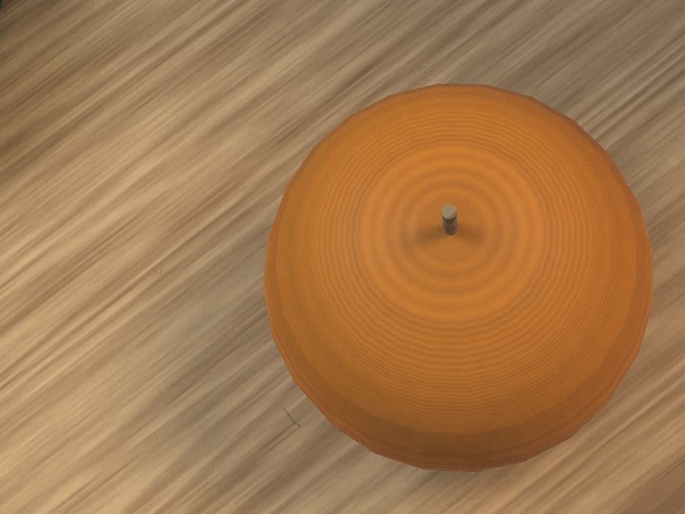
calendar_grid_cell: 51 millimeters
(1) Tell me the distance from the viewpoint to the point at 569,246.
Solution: 230 millimeters.
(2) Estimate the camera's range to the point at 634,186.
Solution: 299 millimeters.
